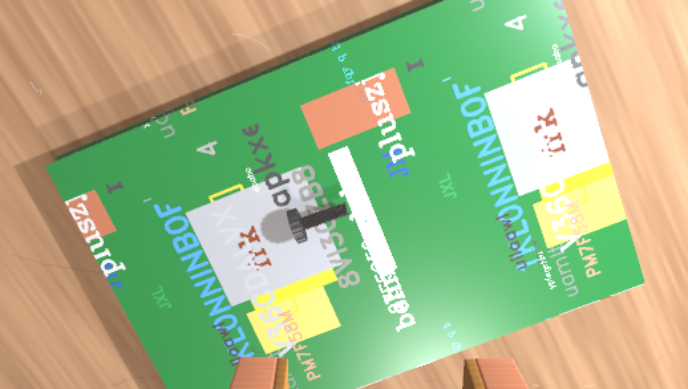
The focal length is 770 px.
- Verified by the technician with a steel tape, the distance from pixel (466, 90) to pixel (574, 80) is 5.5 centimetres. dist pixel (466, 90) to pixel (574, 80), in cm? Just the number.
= 5.5
